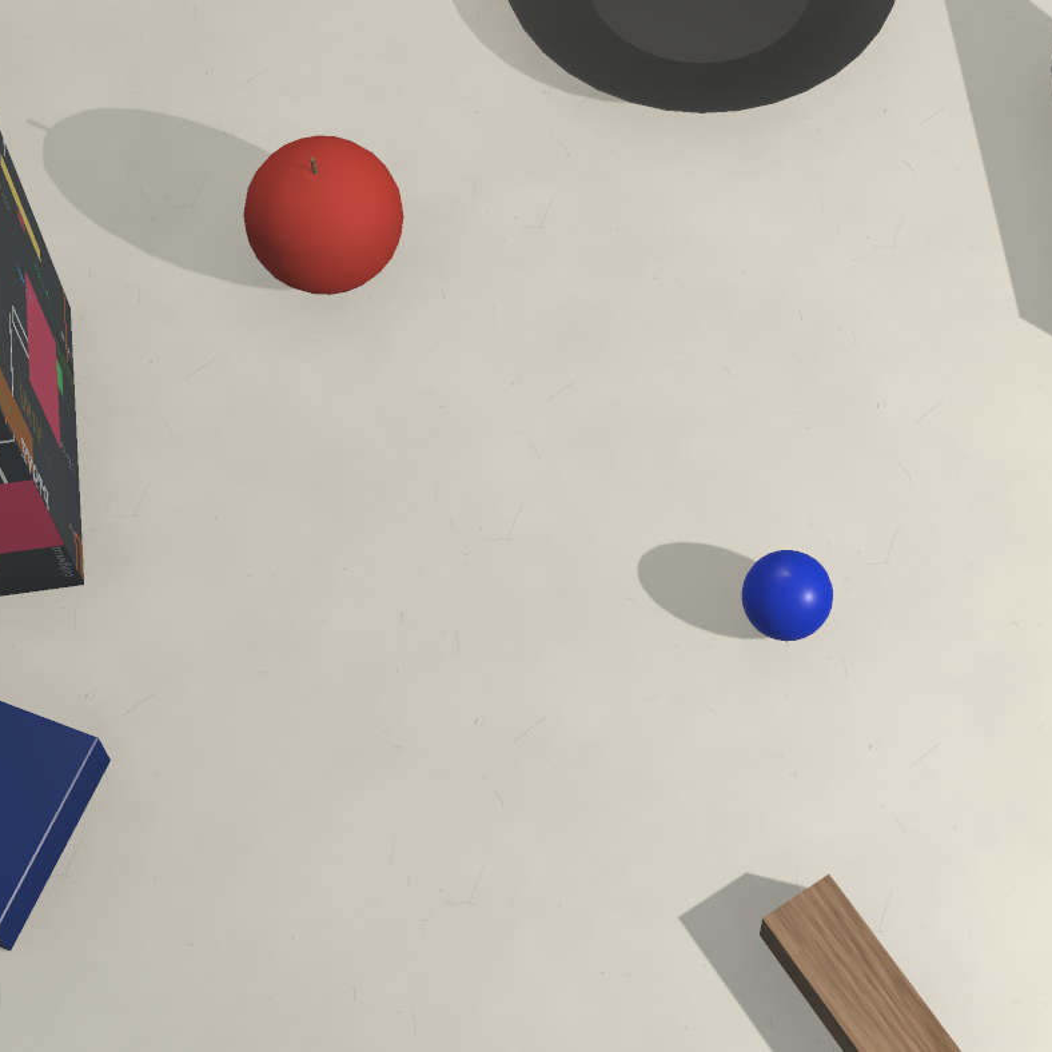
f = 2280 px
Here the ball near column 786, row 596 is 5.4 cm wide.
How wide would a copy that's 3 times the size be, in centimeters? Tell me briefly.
Going by the figure you gave, it's 16.2 cm.
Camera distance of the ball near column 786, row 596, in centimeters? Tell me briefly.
It's 135.3 cm away.
